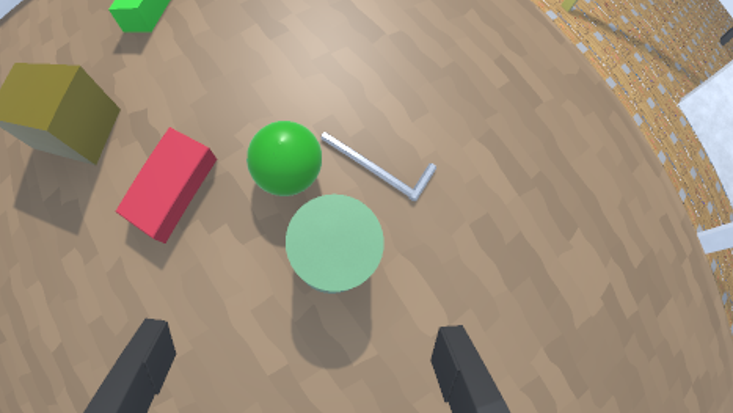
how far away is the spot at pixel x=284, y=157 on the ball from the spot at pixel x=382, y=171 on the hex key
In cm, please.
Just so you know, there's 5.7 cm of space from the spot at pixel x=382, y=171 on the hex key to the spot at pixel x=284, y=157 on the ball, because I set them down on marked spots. 5.7 cm
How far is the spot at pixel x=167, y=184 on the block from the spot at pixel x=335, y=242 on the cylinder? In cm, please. Approx. 9.3 cm
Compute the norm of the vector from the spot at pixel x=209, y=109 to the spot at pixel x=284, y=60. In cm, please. Approx. 5.5 cm
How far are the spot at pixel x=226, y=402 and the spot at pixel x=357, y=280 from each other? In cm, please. Approx. 9.7 cm
